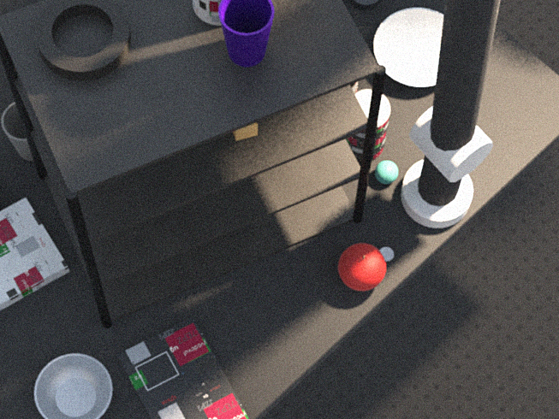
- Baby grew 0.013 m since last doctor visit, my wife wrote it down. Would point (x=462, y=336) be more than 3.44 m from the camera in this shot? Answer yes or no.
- no
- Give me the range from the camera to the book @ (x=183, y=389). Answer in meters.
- 2.1 m
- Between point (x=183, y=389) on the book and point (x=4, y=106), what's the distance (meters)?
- 1.28 m
